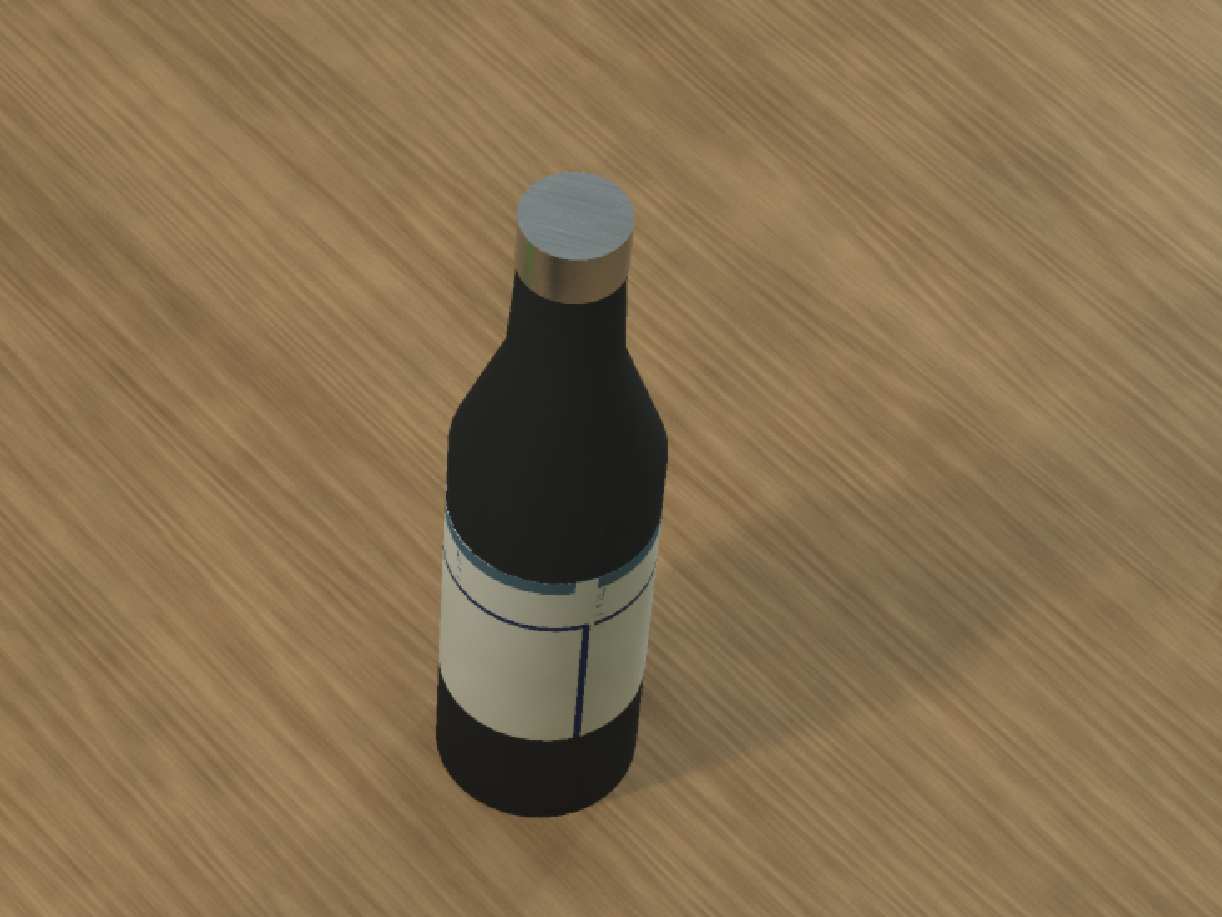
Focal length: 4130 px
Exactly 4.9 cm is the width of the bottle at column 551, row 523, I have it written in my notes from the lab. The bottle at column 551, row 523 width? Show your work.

True size ≈ 4.9 cm (from the question)
Answer: 4.9 cm
